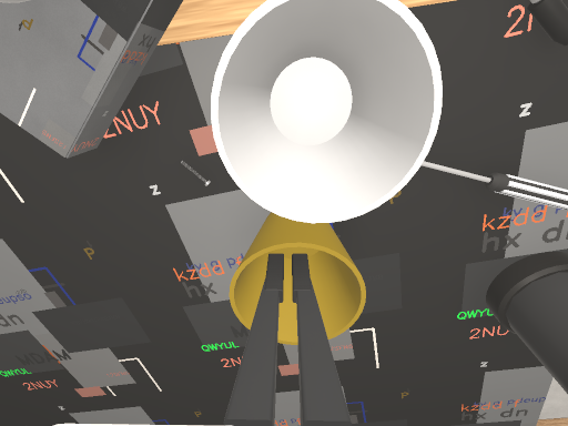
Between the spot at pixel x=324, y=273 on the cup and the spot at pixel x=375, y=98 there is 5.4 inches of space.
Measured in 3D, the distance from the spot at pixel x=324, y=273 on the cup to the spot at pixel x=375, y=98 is 5.4 inches.
